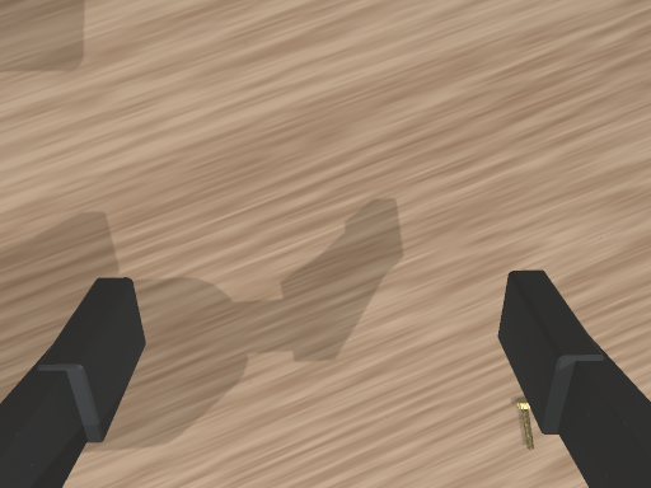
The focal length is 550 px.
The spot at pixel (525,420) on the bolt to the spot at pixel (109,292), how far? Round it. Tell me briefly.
I get 7 inches.
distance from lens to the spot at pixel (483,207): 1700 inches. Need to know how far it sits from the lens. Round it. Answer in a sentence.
It looks closer to 9 inches, so I'd double-check that 1700 inches.
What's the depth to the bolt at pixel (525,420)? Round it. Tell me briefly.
Approximately 9 inches.
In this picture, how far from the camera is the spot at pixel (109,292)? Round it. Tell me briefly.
I'd say 5 inches.
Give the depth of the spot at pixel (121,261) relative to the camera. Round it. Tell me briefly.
Approximately 8 inches.
